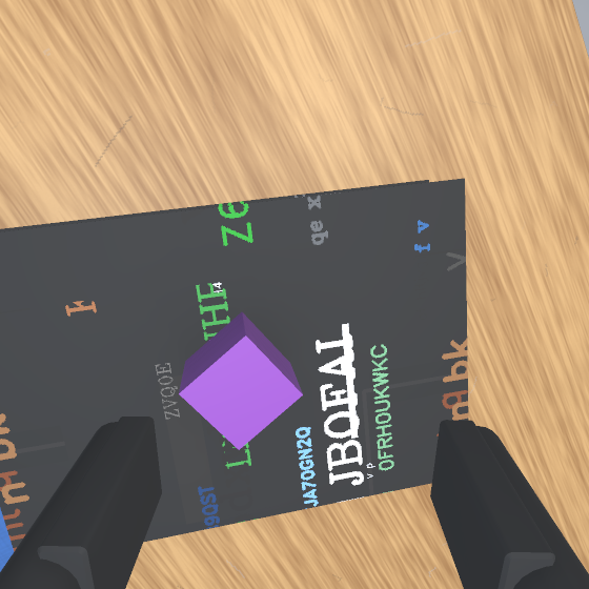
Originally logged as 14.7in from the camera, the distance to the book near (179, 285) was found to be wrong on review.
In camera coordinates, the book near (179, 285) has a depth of 6.4in.
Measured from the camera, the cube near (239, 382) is 5.7in away.
